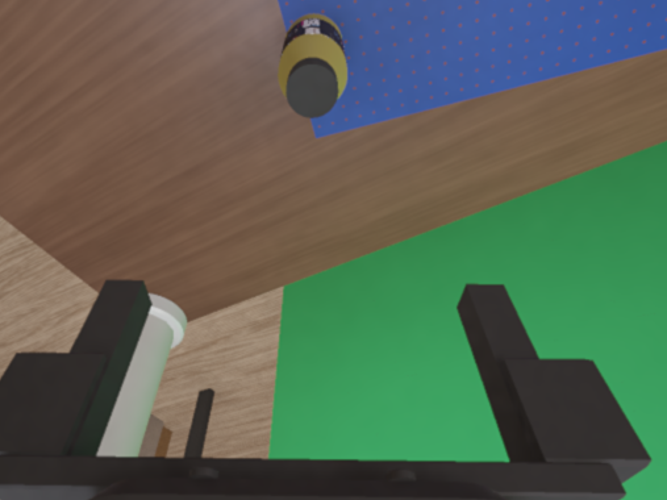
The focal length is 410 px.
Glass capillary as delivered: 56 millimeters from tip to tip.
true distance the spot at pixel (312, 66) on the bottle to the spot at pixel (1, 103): 277 millimeters
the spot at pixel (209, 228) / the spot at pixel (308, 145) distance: 136 millimeters
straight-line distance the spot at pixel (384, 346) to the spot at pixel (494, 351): 648 millimeters
